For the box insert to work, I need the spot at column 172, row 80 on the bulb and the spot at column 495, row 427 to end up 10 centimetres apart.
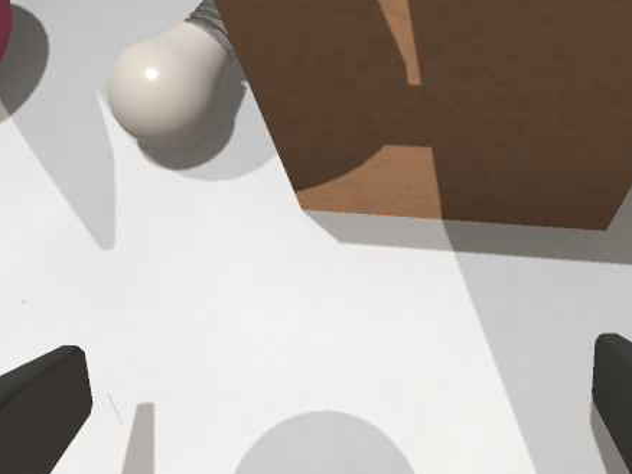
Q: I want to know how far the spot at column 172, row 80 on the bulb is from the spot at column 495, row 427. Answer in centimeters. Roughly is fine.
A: 11 centimetres
